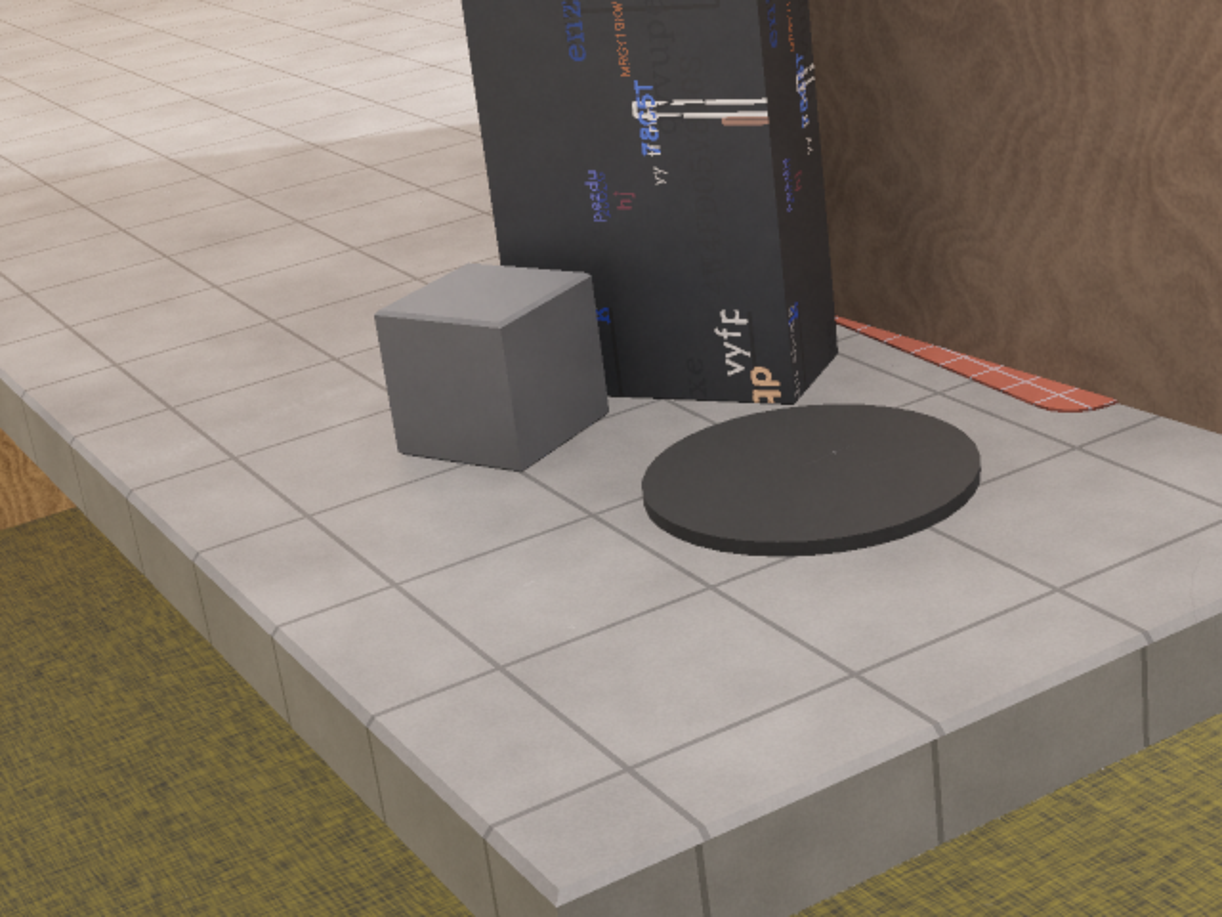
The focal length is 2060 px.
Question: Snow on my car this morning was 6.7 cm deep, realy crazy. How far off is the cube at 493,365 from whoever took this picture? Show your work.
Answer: Real span: about 6.1 cm
Edge pixels: (387, 382), (600, 353)
Span in pixels = sqrt((600 - 387)^2 + (382 - 353)^2) = 215 px
Depth = focal length * real span / span in pixels = 2060 * 6.1 / 215 = 58.4 cm
